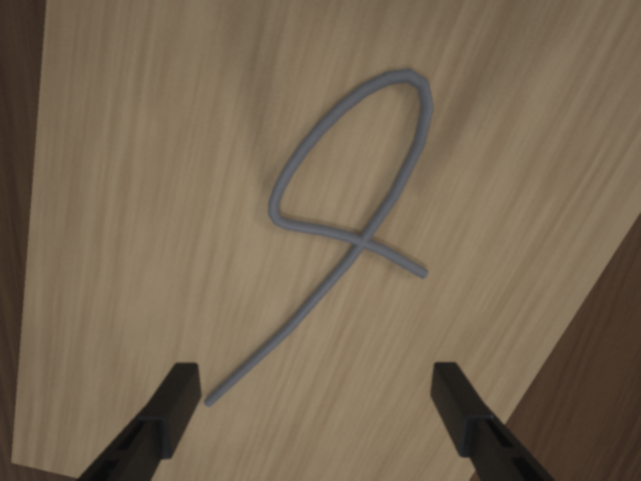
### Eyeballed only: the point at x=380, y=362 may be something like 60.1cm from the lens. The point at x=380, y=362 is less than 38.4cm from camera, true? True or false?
True.

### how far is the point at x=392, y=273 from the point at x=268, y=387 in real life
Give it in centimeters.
About 11.7cm.

